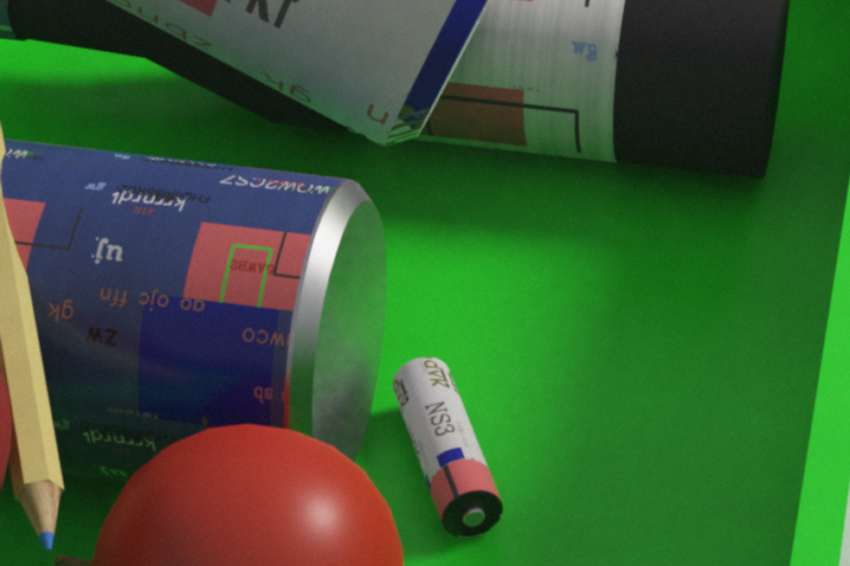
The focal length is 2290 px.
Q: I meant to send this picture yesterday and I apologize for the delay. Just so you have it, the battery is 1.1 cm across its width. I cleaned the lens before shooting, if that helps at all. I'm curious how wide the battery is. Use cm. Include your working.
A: Actual size ≈ 1.1 cm, as given
So the width is 1.1 cm.
